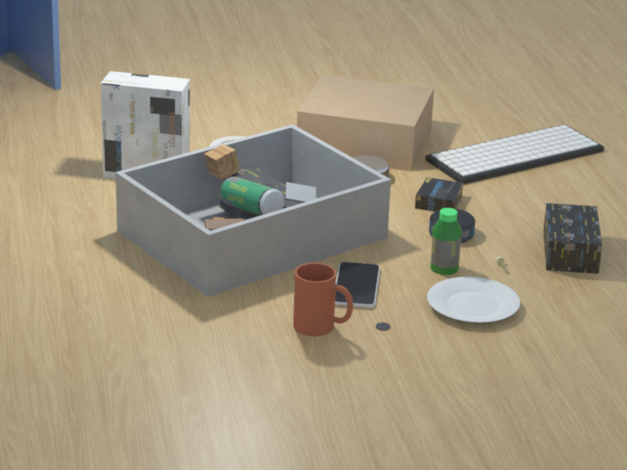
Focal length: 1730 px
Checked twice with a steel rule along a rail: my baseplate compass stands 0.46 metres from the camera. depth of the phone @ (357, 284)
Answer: Around 3.01 metres.
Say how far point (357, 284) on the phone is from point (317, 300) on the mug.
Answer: About 0.19 metres, straight-line.
